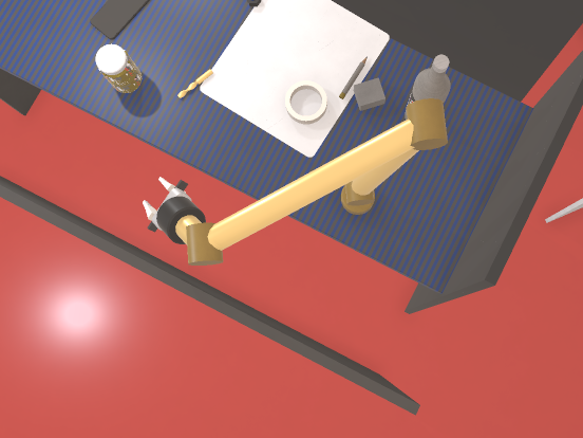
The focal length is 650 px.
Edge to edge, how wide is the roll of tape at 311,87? around 0.1 meters
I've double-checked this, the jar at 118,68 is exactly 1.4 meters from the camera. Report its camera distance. 1.4 meters
